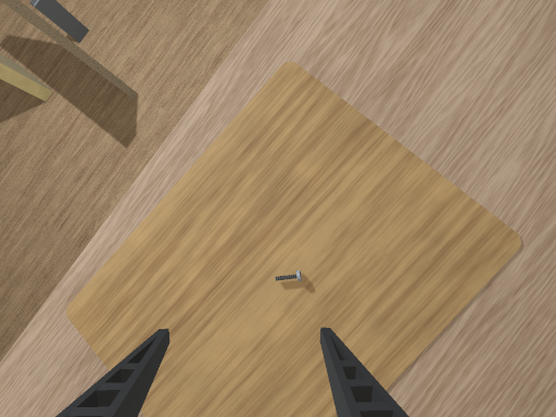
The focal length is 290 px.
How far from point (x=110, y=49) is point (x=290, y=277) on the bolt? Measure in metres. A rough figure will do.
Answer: 1.64 meters
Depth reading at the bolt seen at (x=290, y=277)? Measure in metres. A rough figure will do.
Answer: 0.25 meters
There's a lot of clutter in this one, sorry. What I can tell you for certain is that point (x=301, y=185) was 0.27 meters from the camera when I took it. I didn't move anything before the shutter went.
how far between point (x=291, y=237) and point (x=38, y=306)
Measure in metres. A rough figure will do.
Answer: 1.59 meters
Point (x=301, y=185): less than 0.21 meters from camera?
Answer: no
